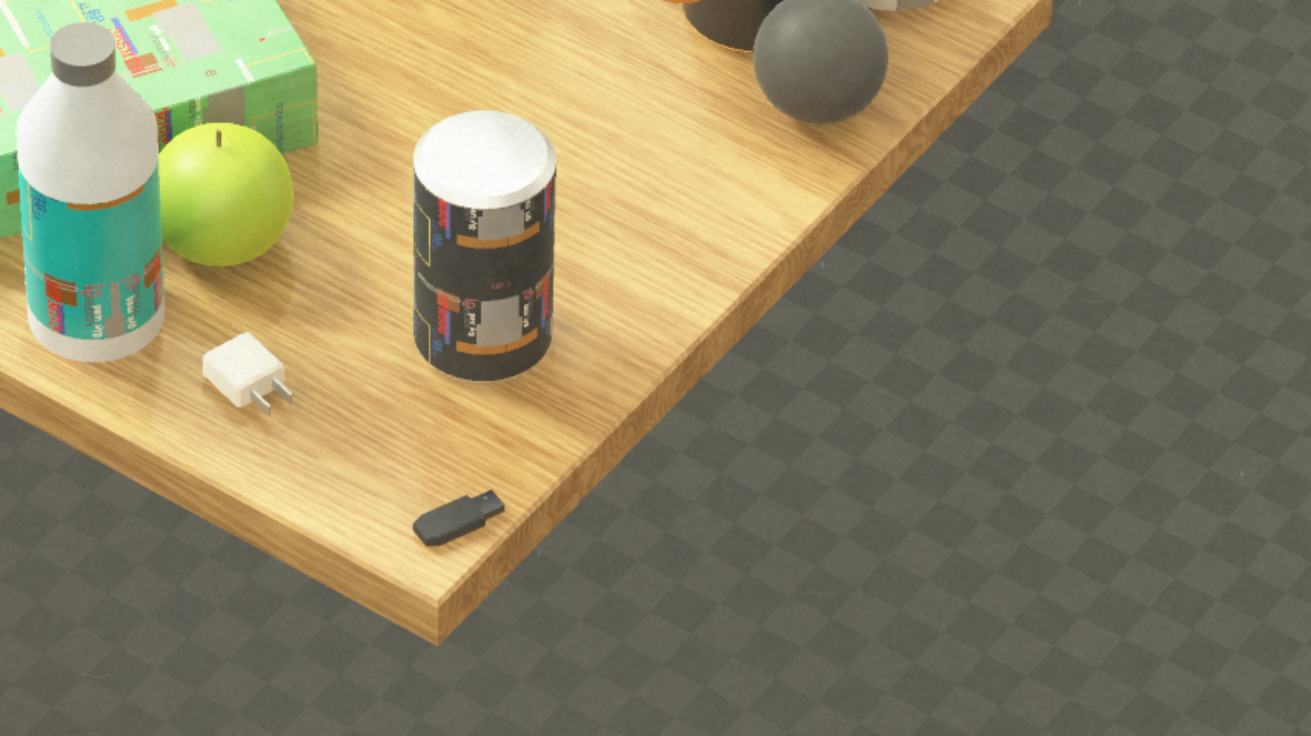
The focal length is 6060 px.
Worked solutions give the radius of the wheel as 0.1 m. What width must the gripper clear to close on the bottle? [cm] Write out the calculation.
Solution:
Distance: about 281.3 cm
Opposite edges: (21, 195), (159, 188)
Span in pixels = sqrt((159 - 21)^2 + (195 - 188)^2) = 138 px
True span = distance * span in pixels / focal length = 281.3 * 138 / 6060 = 6.4 cm
